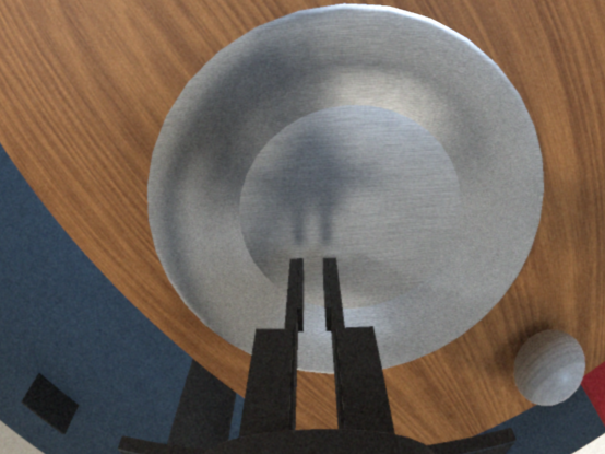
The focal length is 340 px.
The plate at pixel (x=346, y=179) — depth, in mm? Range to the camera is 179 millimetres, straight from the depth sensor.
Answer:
179 mm
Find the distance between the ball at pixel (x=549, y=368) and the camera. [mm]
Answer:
around 195 mm
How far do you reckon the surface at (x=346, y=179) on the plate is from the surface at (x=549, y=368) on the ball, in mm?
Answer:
around 213 mm
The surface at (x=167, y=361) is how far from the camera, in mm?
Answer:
around 1426 mm
